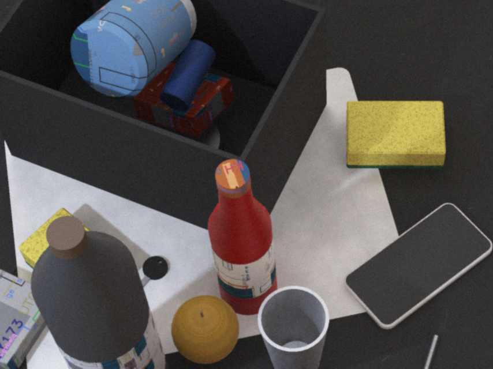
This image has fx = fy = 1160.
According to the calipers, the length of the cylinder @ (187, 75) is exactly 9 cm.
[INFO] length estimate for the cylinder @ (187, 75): 9 cm.
